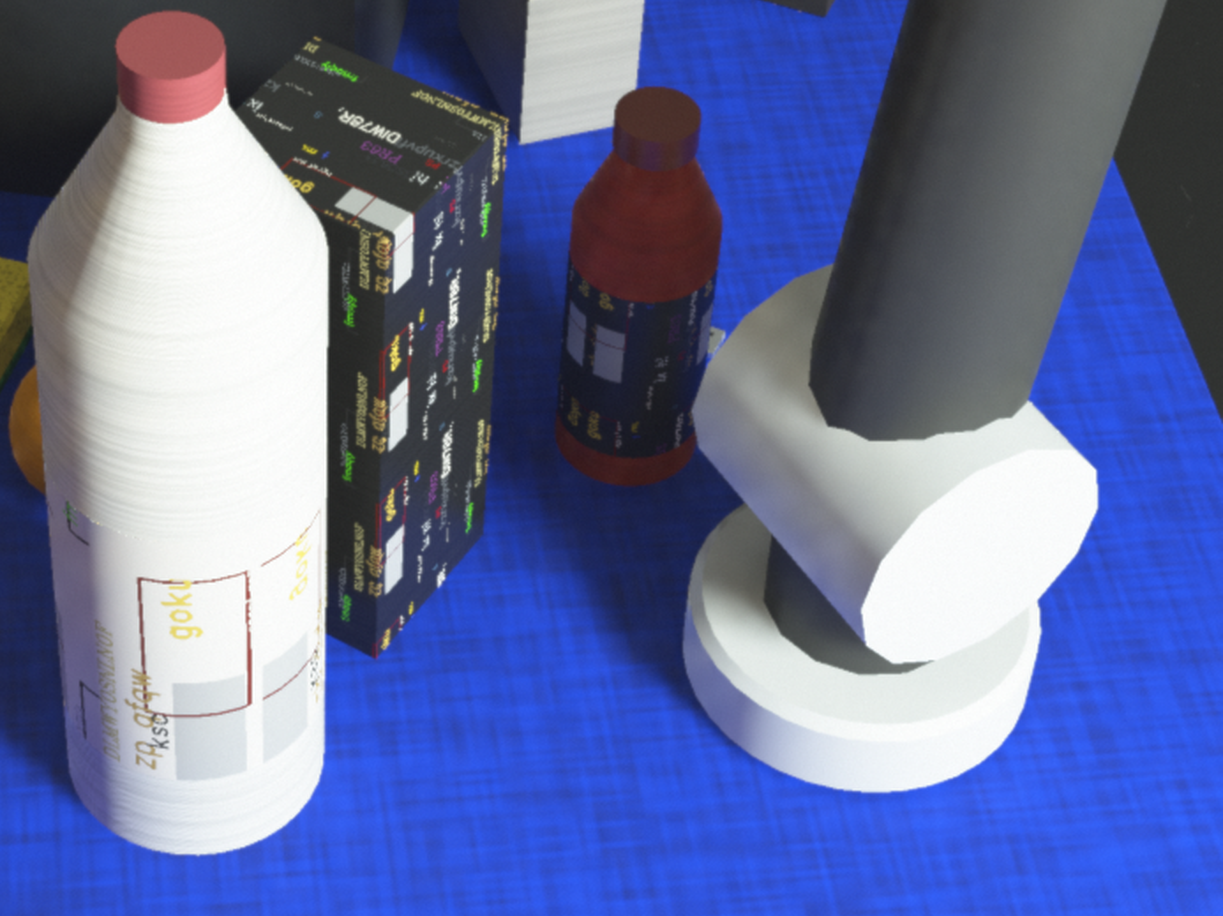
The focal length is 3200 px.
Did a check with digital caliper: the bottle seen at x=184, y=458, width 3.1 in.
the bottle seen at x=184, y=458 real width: 3.1 in
